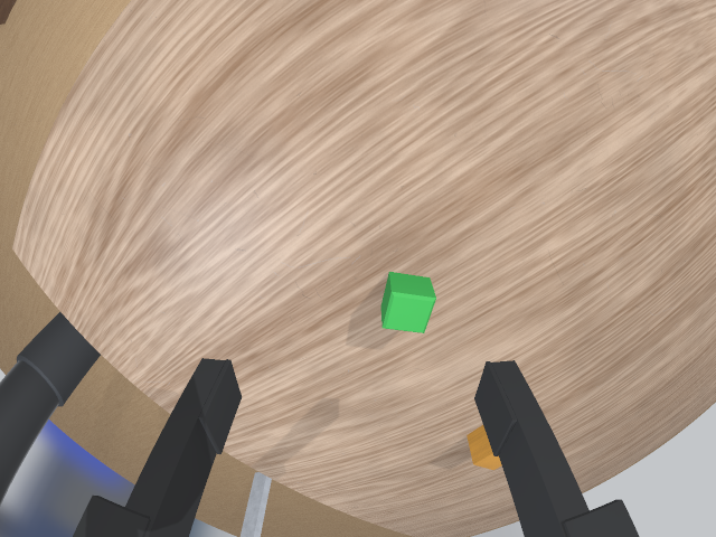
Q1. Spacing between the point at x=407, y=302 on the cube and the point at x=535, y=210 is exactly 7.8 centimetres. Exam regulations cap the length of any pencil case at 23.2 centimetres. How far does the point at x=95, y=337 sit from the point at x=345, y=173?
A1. 23.3 centimetres.

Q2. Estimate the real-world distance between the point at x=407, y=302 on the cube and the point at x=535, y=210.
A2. 7.8 centimetres.

